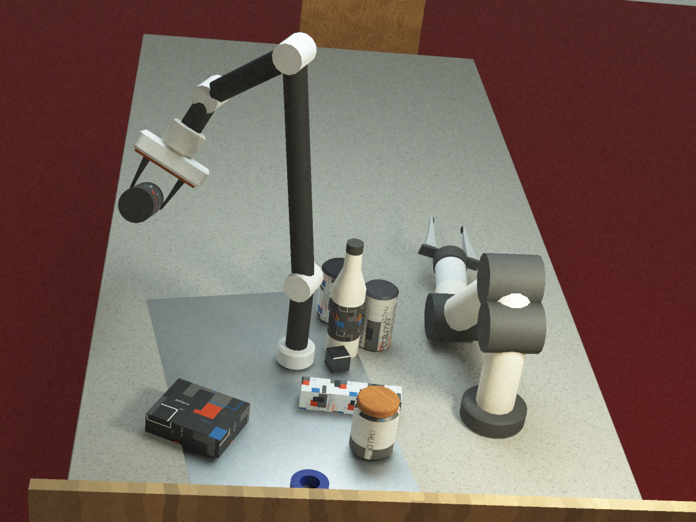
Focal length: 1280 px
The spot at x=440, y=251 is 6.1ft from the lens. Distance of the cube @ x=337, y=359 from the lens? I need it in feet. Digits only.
5.5

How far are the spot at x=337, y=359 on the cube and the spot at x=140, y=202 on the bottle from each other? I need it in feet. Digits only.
1.1

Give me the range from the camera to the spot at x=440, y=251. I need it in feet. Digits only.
6.1

